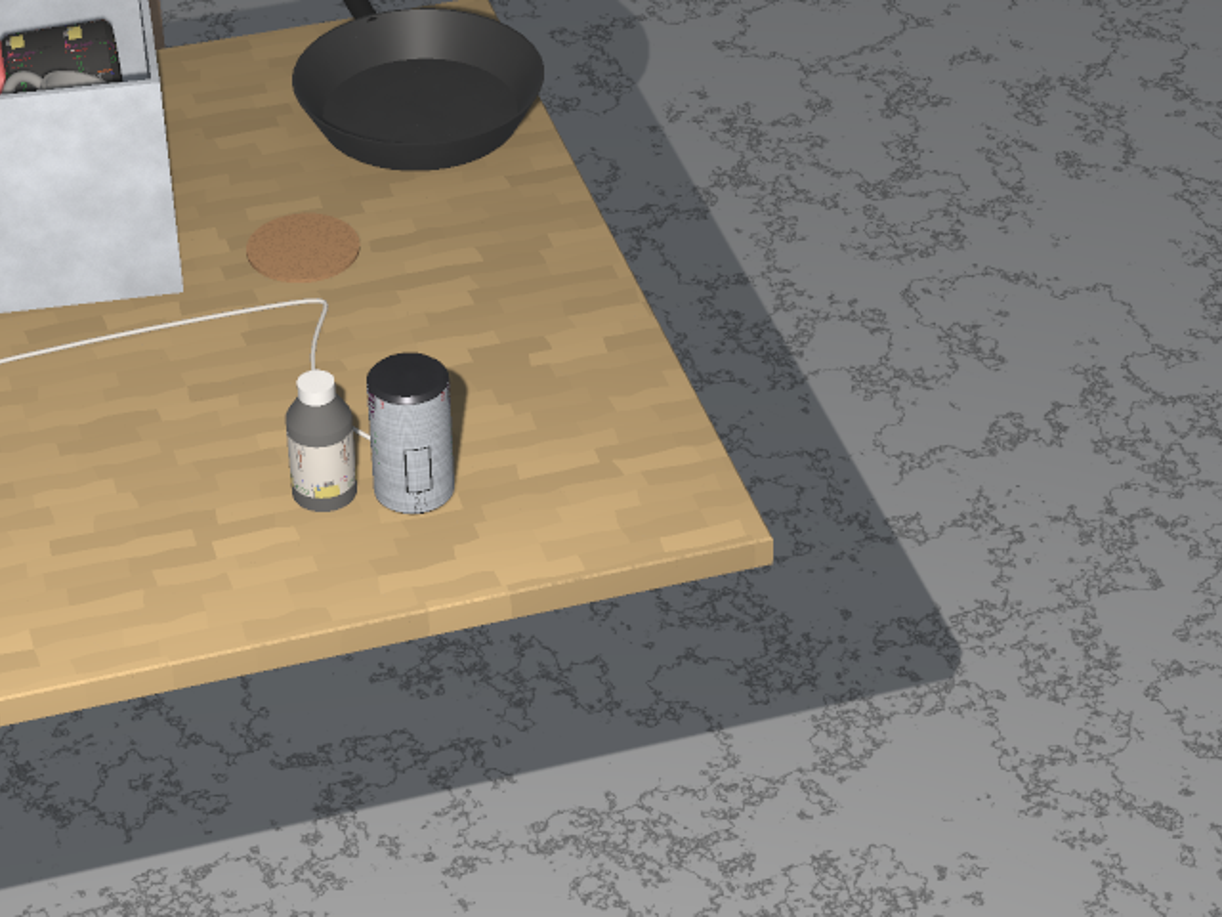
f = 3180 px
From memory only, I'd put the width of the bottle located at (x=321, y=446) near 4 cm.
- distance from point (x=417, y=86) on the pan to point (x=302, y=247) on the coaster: 28 cm.
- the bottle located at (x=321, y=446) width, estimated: 5 cm.
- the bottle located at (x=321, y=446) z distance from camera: 255 cm.
